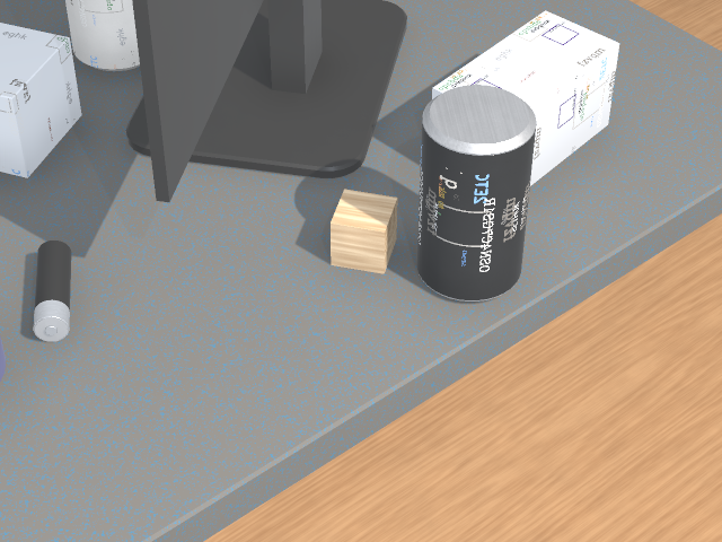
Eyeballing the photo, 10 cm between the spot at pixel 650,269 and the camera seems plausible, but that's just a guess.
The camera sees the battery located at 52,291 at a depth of 87.5 cm.
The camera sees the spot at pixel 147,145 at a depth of 100.2 cm.
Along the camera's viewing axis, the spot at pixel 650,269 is 213.5 cm out.
